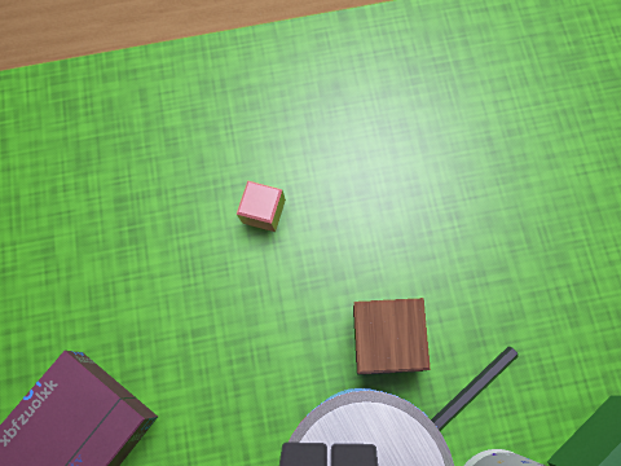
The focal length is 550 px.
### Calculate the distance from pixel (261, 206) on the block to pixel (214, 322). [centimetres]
7.7 cm.

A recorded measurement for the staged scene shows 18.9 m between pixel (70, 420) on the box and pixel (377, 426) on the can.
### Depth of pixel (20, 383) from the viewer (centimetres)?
33.8 cm.

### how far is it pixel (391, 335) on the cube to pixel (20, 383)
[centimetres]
22.4 cm.

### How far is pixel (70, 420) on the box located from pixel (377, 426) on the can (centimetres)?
It looks closer to 18.9 cm, so I'd double-check that 18.9 m.

